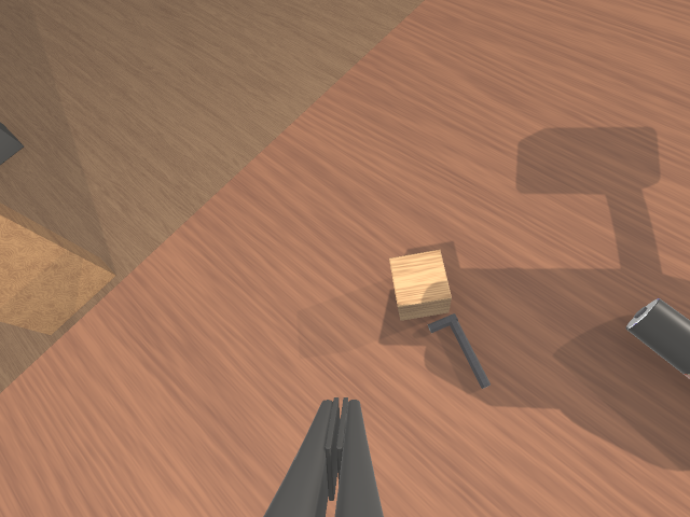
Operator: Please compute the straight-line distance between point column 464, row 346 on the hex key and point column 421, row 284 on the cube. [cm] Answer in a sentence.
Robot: Measured in 3D, the distance from point column 464, row 346 on the hex key to point column 421, row 284 on the cube is 4 cm.
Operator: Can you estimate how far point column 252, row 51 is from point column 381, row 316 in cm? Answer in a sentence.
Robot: The 3D distance between point column 381, row 316 and point column 252, row 51 comes to 170 cm.
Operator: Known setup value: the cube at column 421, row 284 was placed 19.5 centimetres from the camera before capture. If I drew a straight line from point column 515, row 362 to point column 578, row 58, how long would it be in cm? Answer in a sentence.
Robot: The direct distance between point column 515, row 362 and point column 578, row 58 works out to 22.3 cm.
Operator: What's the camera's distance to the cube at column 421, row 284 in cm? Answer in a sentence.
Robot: The distance between the lens and the cube at column 421, row 284 is 19.5 cm.
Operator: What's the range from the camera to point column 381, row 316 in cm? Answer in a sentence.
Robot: The scene depth at point column 381, row 316 is 22 cm.
